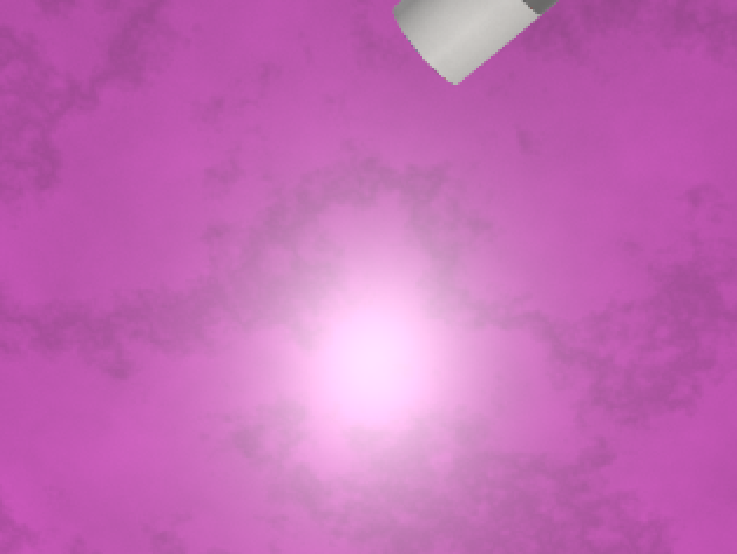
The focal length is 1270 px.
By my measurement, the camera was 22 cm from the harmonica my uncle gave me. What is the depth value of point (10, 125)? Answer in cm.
Approx. 46 cm
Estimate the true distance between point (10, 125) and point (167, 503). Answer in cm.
Approx. 16.5 cm
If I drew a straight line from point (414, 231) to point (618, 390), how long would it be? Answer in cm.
Approx. 10.1 cm
